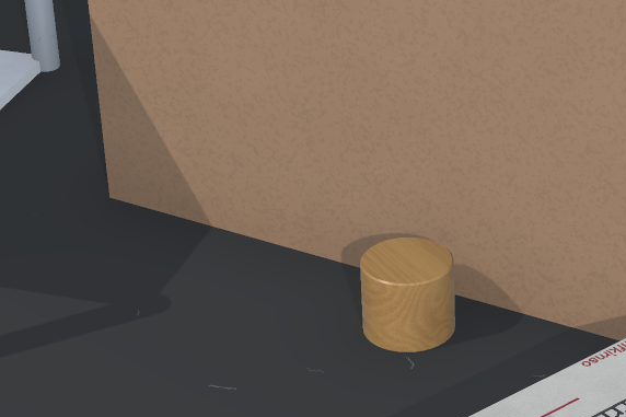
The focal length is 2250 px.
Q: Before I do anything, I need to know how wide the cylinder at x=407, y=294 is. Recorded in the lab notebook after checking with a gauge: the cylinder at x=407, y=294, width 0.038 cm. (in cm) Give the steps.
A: 0.038 cm can't be right, so I'll go by the picture.
Distance ≈ 91.2 cm
Endpoints: (361, 296), (454, 293)
Size in pixels = sqrt((454 - 361)^2 + (296 - 293)^2) = 93 px
Actual size = distance * size in pixels / focal length = 91.2 * 93 / 2250 = 3.8 cm
